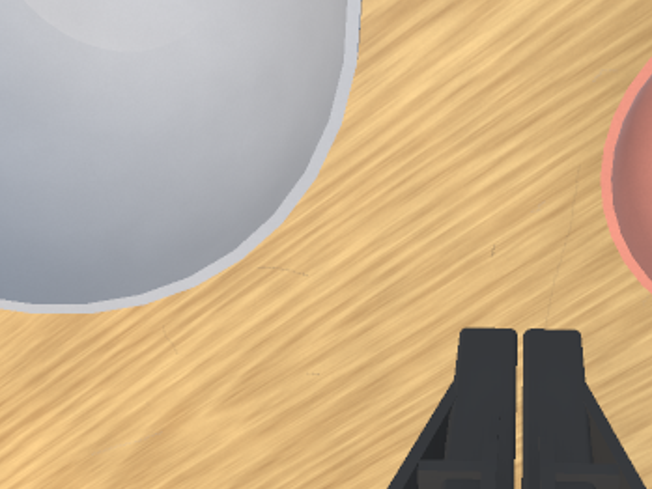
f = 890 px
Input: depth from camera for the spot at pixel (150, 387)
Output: The z-distance from the camera to the spot at pixel (150, 387) is 0.352 m.
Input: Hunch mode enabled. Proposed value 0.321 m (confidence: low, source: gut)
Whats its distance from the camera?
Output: The spot at pixel (150, 387) sits 0.352 m from the camera.
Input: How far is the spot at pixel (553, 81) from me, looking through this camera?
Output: The camera sees the spot at pixel (553, 81) at a depth of 0.259 m.
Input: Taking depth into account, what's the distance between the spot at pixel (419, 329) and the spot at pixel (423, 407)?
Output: Measured in 3D, the distance from the spot at pixel (419, 329) to the spot at pixel (423, 407) is 0.033 m.
